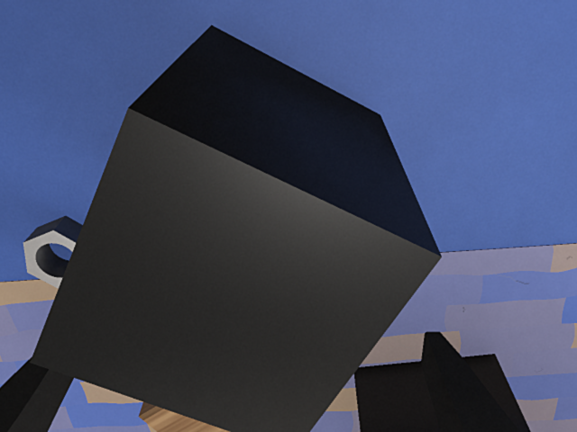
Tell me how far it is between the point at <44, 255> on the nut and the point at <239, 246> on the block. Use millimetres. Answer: About 96 mm apart.
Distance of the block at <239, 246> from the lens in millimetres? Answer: The depth is 74 mm.
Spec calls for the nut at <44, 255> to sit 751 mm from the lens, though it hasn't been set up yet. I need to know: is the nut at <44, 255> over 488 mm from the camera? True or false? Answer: false
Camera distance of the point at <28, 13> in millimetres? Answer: Maybe 124 mm.
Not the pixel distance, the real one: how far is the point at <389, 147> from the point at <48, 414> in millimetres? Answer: Close to 85 mm.
